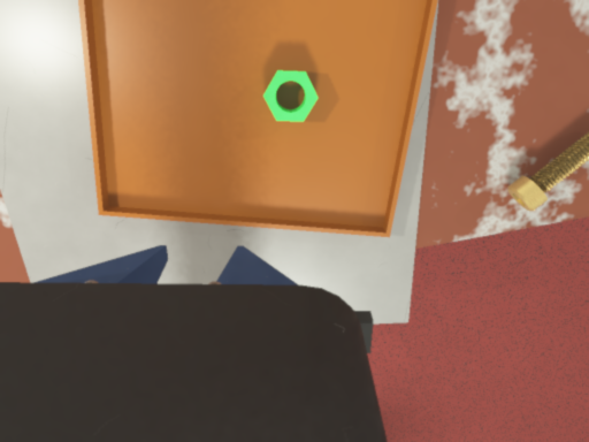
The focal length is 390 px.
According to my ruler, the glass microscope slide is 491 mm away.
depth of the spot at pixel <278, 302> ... 94 mm.
